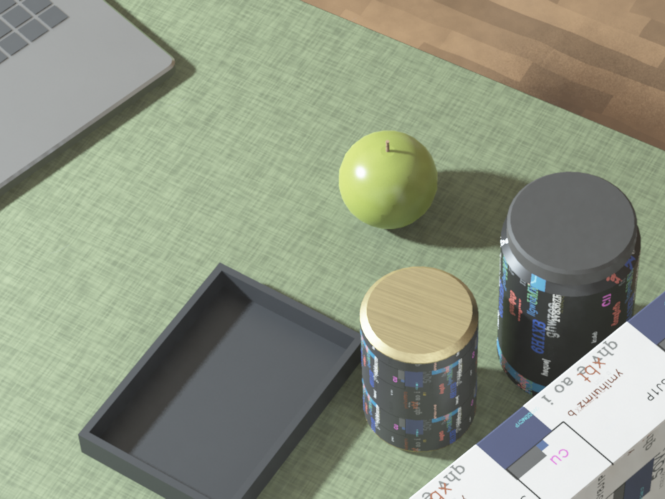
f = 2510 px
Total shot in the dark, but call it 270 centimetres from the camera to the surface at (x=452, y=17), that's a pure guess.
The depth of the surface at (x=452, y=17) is 276 centimetres.
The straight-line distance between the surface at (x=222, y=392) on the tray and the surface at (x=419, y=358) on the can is 17 centimetres.
